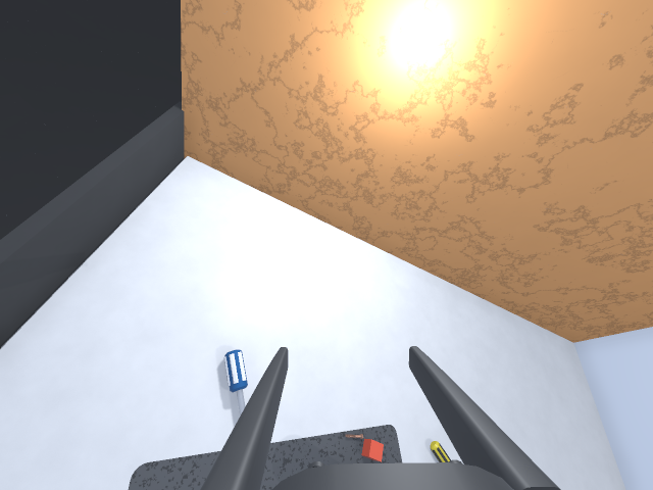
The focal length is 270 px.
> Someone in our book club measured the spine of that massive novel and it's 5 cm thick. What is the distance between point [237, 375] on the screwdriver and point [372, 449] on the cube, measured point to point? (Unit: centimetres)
~24 cm
